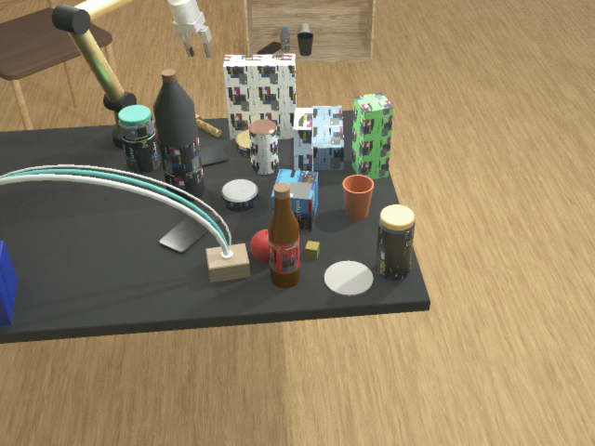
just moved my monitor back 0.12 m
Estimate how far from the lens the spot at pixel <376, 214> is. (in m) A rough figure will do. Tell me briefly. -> Somewhere near 1.6 m.
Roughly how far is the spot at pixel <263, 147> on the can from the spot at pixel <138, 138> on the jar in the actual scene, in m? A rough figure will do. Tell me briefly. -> I get 0.3 m.
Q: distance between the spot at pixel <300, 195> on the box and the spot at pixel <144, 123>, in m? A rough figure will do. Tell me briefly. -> Estimated: 0.4 m.
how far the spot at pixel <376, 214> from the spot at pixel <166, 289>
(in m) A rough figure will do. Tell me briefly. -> ~0.5 m
